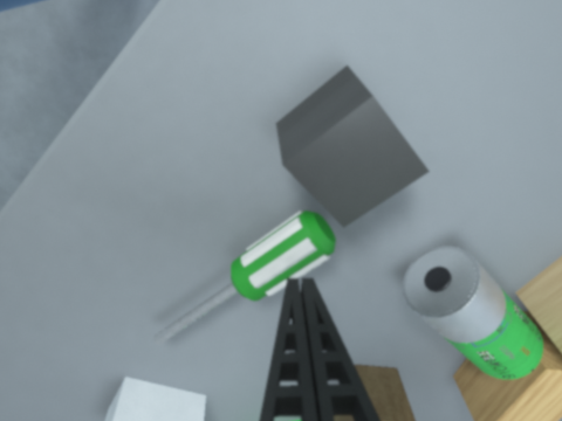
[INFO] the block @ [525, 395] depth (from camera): 7.3 inches
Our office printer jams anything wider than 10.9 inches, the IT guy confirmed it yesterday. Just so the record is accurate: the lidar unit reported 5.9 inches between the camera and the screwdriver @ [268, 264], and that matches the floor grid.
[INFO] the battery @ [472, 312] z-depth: 6 inches
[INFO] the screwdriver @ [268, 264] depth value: 5.9 inches
